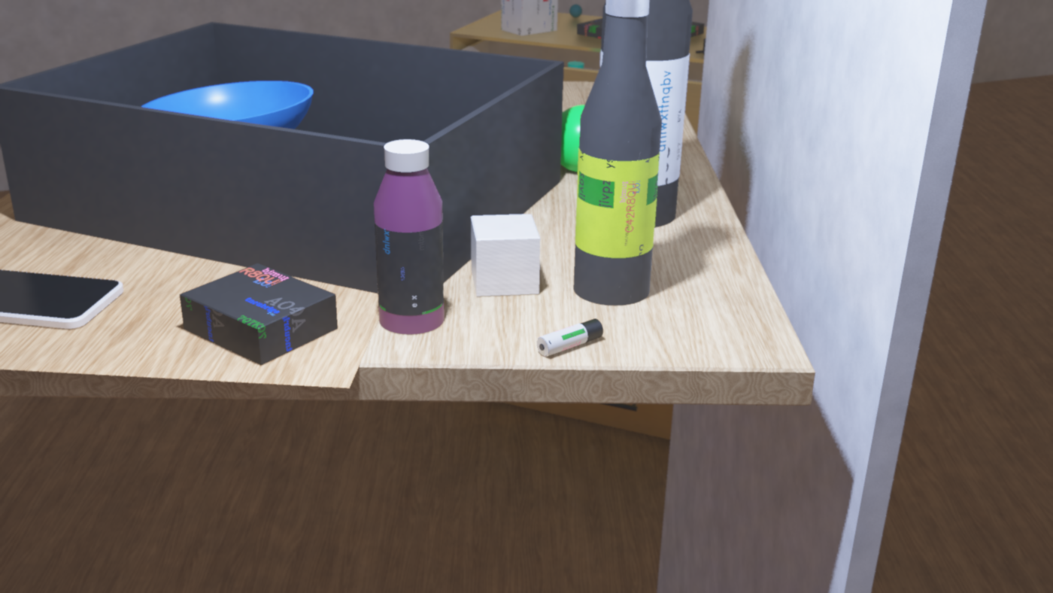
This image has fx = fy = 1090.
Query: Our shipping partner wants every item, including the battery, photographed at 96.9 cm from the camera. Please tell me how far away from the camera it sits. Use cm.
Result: 75.8 cm
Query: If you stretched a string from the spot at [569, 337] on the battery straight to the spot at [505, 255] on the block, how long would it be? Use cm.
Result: 10.2 cm
